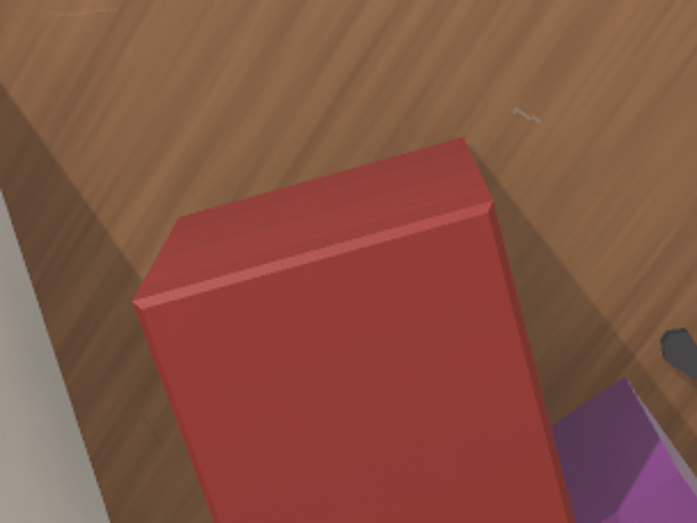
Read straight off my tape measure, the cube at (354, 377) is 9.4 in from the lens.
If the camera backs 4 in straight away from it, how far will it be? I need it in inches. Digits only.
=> 13.4
